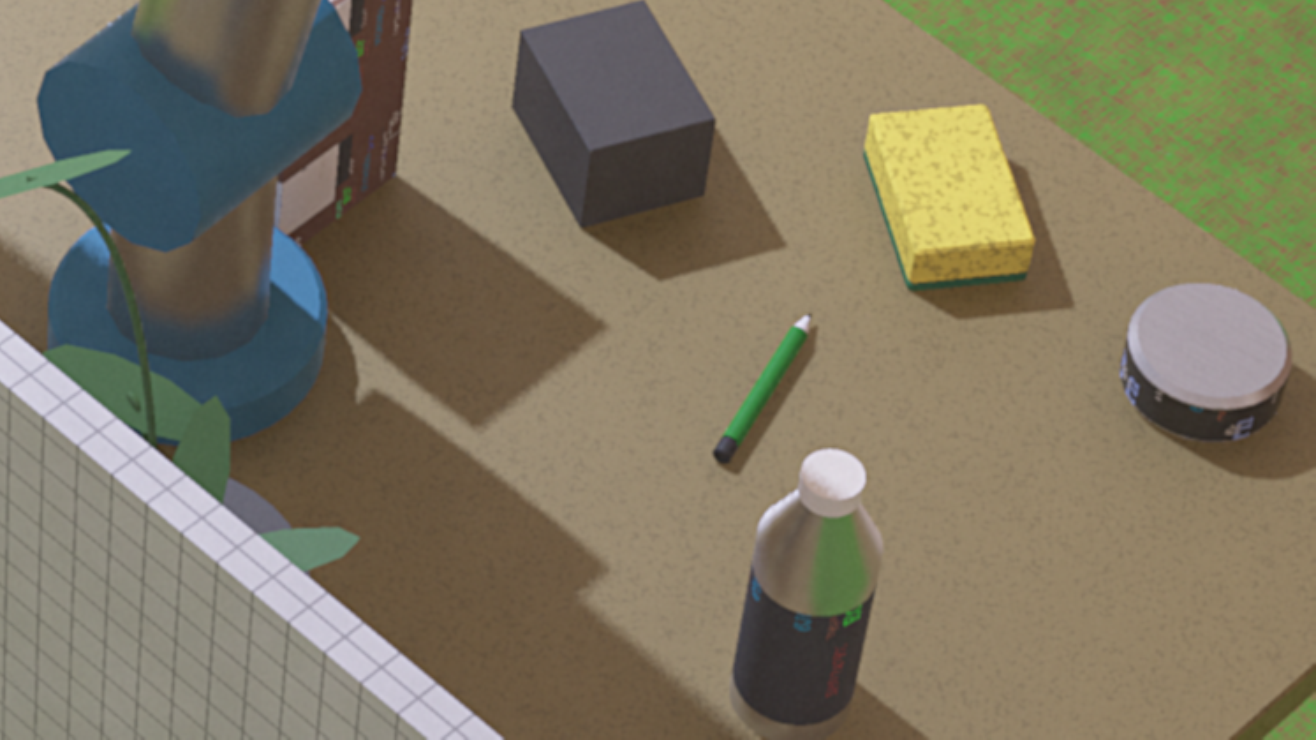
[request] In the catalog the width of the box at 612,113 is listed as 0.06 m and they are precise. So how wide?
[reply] 0.06 m
